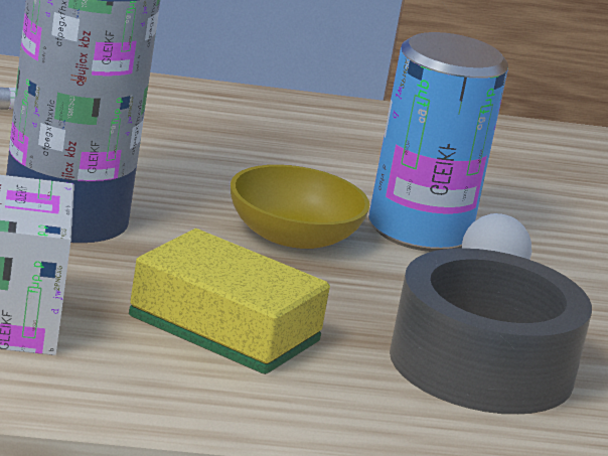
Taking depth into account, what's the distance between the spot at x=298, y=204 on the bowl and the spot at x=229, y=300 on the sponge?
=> 20.7 cm.
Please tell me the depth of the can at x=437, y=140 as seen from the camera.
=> 132.3 cm.
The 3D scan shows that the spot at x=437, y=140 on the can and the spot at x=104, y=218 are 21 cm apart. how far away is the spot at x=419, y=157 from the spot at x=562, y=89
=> 115.9 cm.
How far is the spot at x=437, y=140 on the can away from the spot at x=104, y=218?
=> 21 cm.
